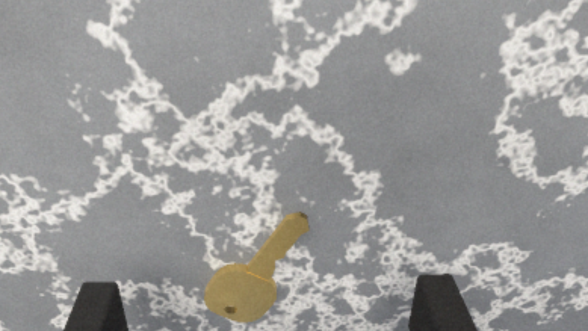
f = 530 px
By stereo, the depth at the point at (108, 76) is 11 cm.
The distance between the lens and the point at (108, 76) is 11 cm.
